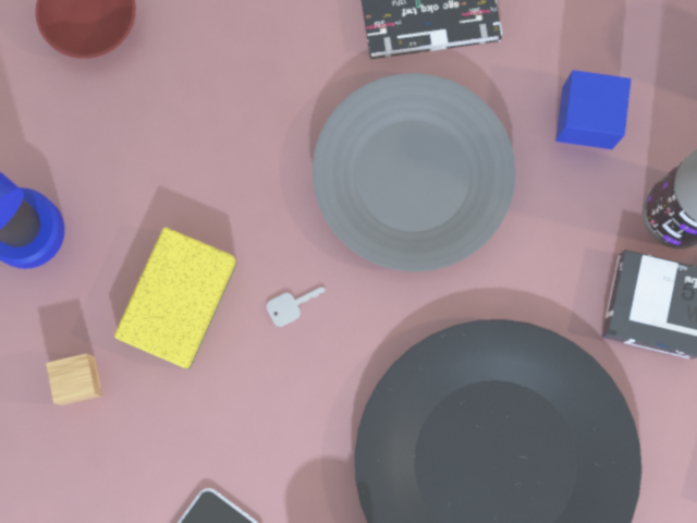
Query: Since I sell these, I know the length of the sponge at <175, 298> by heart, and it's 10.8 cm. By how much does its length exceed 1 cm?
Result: Going by the figure you gave, it's 9.8 cm.
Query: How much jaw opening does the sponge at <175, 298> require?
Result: 7.4 cm
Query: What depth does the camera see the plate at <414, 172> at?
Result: Depth: 114.7 cm.
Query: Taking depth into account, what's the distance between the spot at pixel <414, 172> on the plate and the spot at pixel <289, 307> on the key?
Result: 17.1 cm
